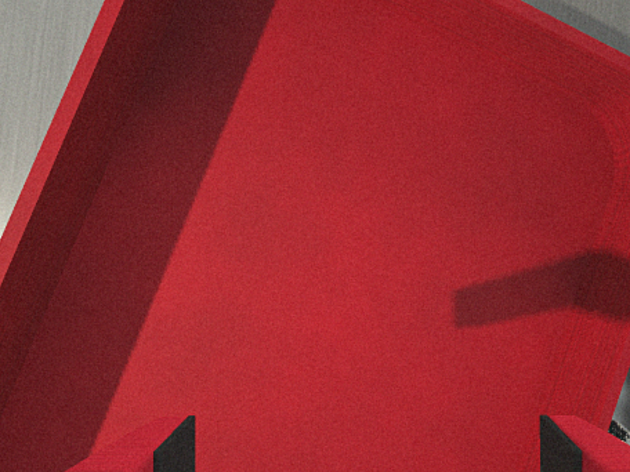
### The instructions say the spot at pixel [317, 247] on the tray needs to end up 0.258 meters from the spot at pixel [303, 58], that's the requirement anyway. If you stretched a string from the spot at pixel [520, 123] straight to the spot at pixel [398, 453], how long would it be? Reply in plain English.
About 0.156 meters apart.

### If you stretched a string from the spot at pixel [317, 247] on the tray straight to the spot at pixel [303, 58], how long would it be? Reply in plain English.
Roughly 0.079 meters in a straight line.

